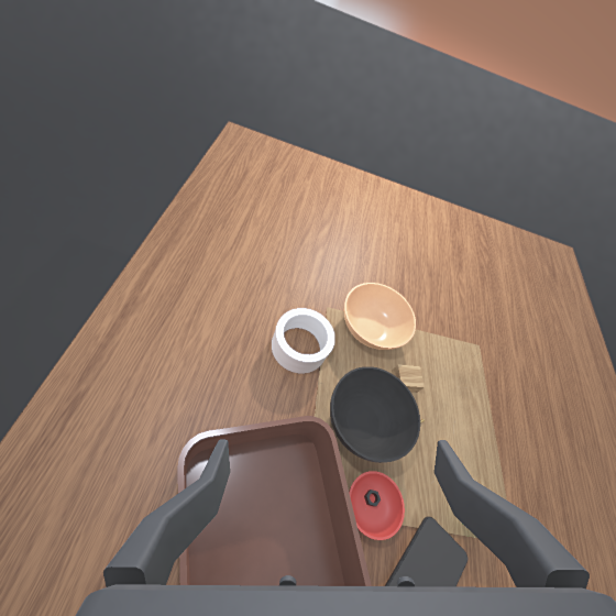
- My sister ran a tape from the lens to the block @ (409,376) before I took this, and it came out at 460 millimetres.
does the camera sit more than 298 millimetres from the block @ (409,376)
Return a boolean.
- true
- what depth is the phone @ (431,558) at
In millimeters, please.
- The camera is 363 millimetres from the phone @ (431,558).
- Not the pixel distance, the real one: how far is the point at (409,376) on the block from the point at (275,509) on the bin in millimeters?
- It comes to 229 millimetres.
